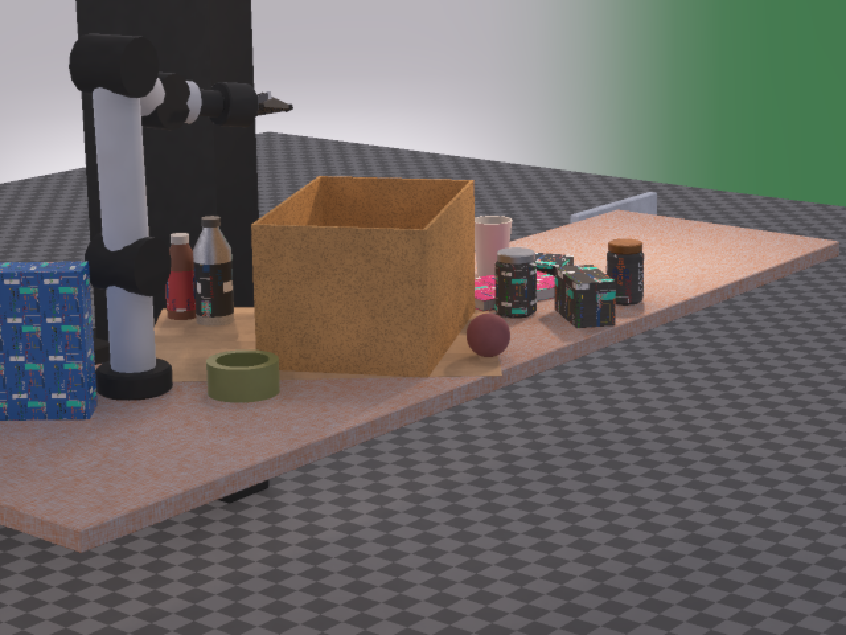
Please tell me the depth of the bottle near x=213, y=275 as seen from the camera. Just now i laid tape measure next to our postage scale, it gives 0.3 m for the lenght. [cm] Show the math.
Physical size: about 17.7 cm
Edge pixels: (210, 216), (215, 325)
Size in pixels = sqrt((215 - 210)^2 + (325 - 216)^2) = 109 px
Focal length: about 1880 px
Distance = focal length * physical size / size in pixels = 1880 * 17.7 / 109 = 305.3 cm
